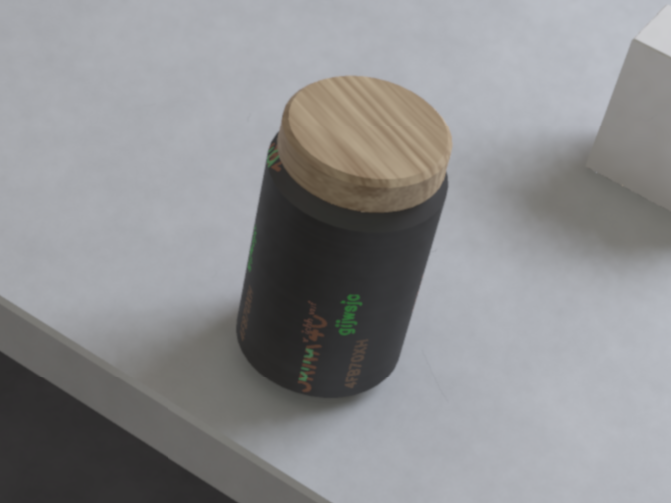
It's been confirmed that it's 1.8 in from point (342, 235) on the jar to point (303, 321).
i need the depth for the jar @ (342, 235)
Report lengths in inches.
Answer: The camera is 21.2 in from the jar @ (342, 235).
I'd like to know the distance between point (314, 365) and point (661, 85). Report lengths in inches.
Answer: It comes to 8.4 in.
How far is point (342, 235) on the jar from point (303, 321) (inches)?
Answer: 1.8 in
